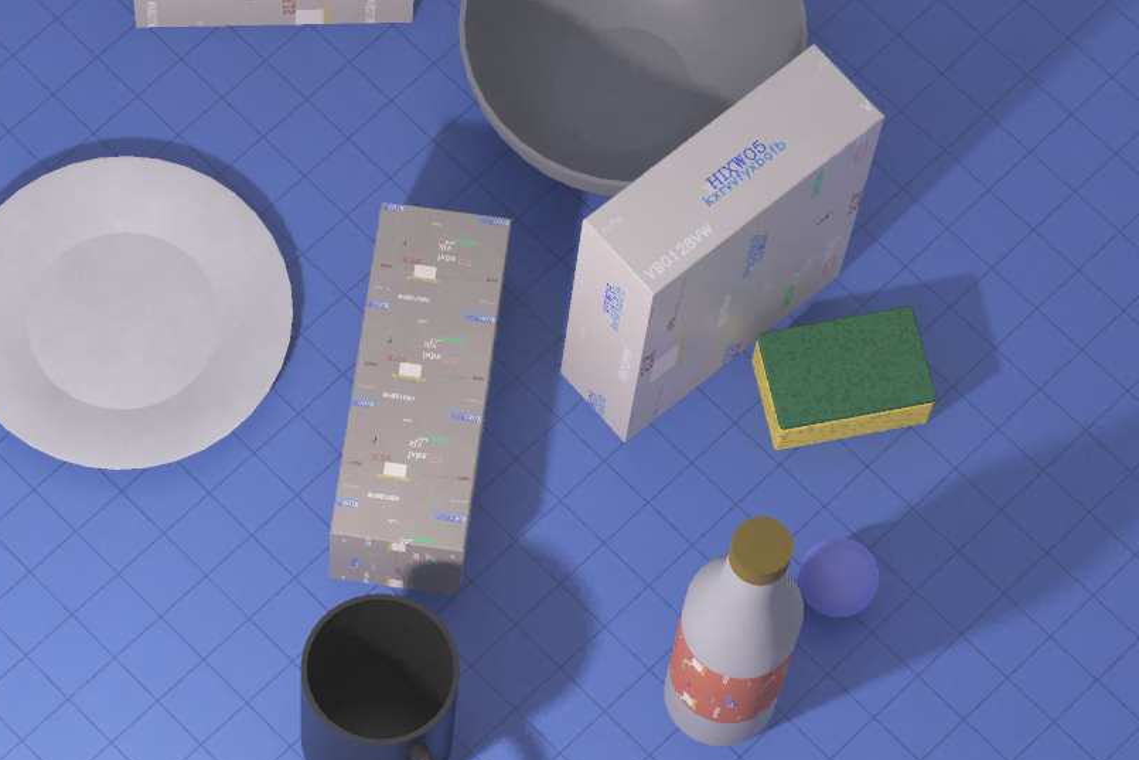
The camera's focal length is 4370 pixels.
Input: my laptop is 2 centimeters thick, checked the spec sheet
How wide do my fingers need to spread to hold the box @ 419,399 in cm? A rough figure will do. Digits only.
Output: 7
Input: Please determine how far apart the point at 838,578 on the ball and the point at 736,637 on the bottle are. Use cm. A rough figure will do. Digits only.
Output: 15
